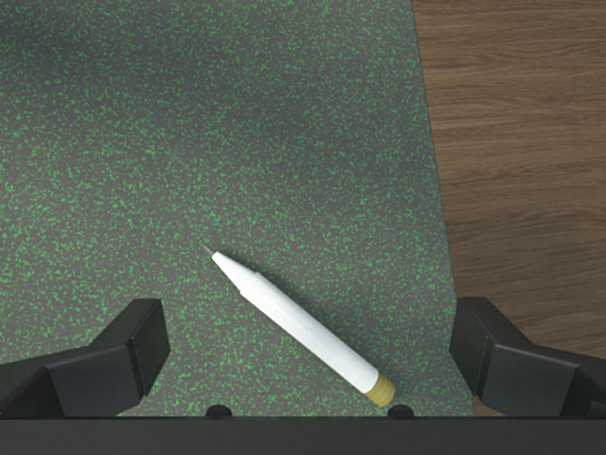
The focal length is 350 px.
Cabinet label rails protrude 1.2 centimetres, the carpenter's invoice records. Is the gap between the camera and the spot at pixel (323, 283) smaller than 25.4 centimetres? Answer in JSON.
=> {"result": true}
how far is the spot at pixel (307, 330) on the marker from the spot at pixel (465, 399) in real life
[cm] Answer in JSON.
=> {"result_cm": 10.4}
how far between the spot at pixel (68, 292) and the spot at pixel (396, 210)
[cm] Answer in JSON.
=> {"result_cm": 18}
